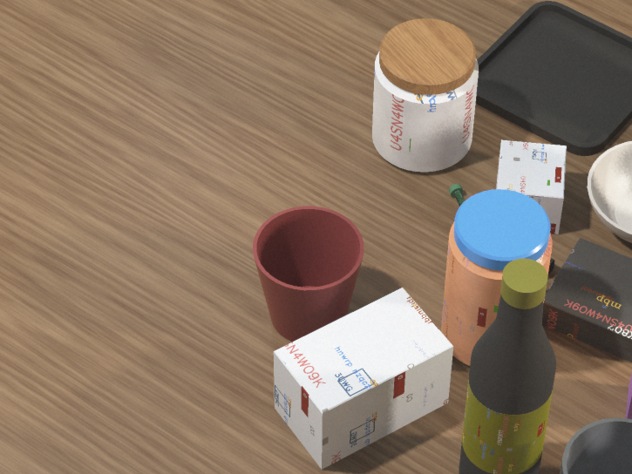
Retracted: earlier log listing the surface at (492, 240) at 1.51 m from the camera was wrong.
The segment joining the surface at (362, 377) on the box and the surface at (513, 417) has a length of 0.13 m.
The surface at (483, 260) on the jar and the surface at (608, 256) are 0.18 m apart.
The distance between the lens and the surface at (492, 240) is 1.43 m.
